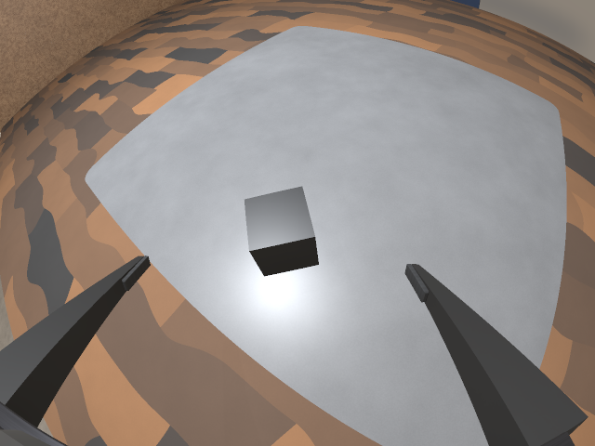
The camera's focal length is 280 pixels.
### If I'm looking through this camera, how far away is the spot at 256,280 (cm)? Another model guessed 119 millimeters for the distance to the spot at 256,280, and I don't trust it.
15.8 cm

